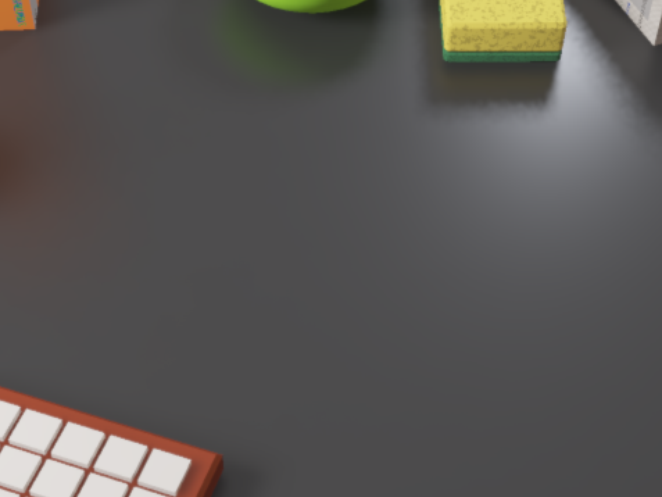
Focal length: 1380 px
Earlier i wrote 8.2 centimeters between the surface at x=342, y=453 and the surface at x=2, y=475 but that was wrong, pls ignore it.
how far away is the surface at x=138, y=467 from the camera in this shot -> 54.1 centimeters
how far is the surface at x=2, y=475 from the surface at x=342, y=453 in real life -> 13.8 centimeters
